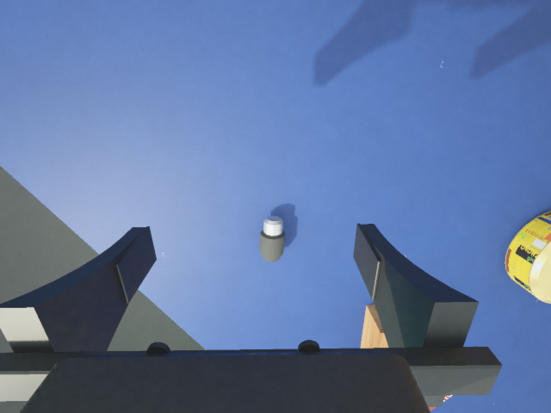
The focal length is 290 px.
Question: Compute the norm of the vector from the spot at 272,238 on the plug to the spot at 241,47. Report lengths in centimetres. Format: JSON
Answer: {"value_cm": 14.3}

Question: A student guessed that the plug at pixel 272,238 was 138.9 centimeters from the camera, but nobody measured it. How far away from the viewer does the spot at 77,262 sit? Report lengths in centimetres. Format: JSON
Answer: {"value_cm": 119.3}

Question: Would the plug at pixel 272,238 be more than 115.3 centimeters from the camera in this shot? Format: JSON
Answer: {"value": false}

